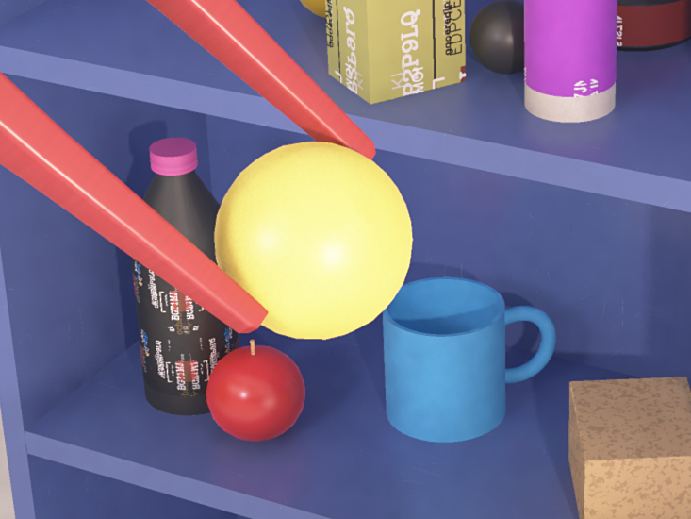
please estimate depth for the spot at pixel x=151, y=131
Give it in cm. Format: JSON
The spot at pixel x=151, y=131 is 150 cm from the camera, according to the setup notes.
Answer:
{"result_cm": 150}
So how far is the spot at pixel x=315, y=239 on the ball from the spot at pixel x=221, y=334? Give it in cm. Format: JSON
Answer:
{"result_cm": 98.8}
